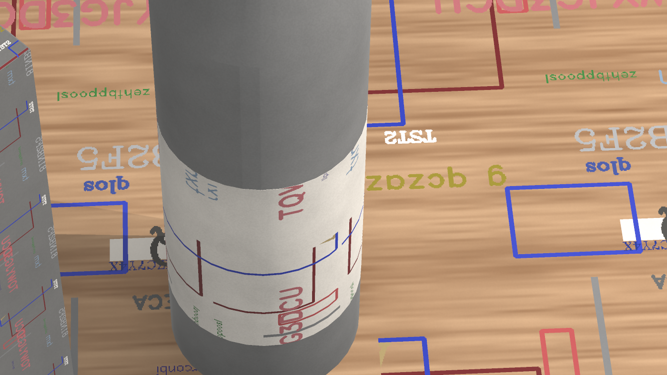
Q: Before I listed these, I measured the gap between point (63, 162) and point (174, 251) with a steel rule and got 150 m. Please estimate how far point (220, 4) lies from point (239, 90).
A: roughly 38 mm
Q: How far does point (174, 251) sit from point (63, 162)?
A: I think there's been a mix-up: it looks like 150 mm, not 150 m.
